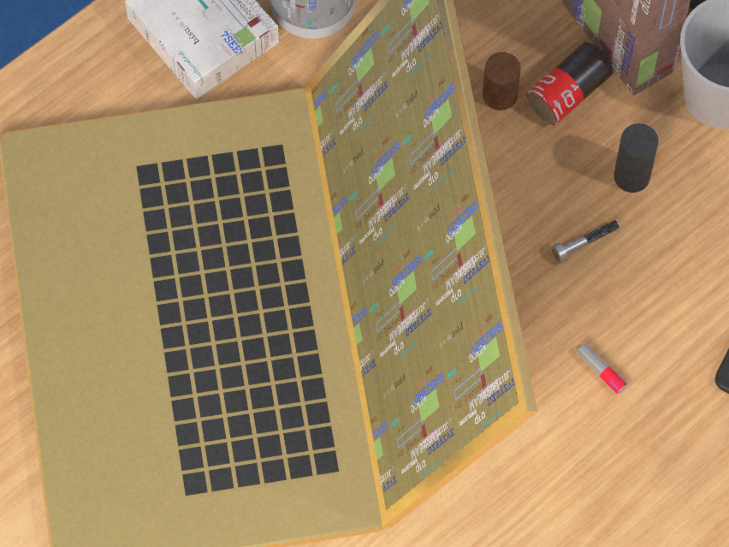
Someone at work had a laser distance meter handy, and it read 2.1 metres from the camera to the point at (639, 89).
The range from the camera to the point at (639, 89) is 2.1 metres.
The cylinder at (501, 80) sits 2.1 metres from the camera.
